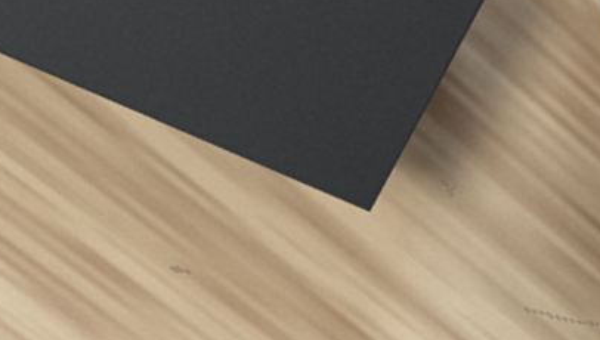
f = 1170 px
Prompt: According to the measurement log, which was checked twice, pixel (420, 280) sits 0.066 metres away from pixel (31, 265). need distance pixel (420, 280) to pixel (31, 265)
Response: 0.066 metres

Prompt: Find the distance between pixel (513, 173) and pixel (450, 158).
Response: ~0.011 metres

